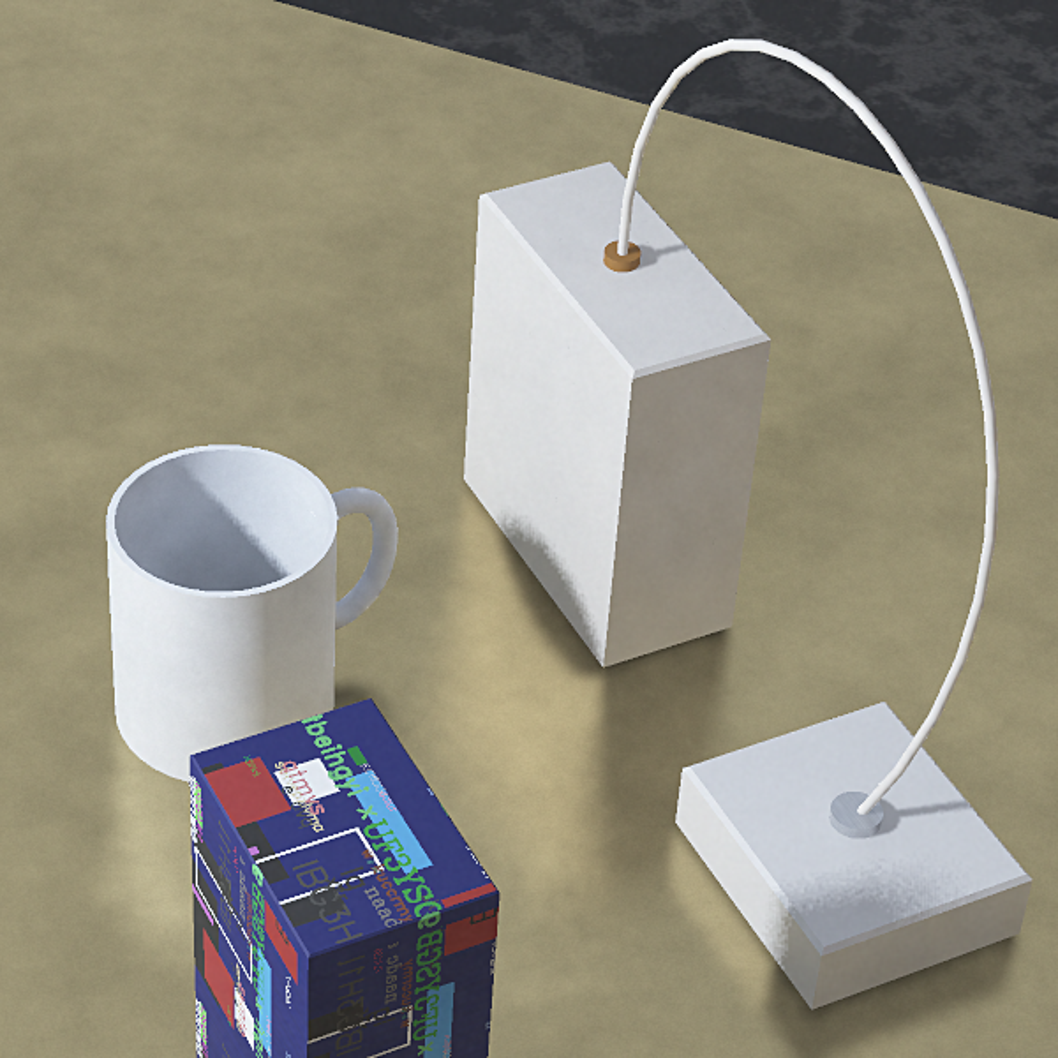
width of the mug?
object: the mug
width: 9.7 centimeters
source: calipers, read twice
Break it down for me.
Real size = 9.7 cm (given)
Answer: 9.7 cm
